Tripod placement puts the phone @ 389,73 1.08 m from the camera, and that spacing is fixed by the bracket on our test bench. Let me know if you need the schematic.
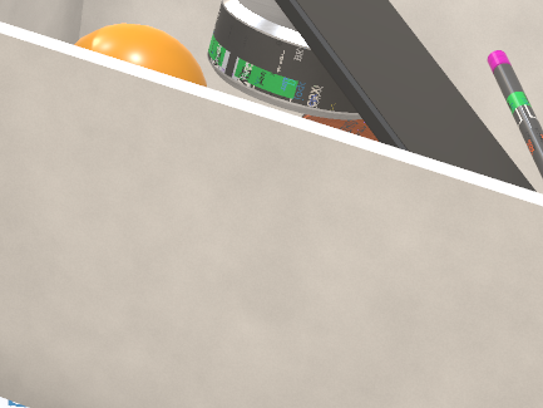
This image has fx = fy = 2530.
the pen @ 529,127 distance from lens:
1.09 m
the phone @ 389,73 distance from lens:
1.08 m
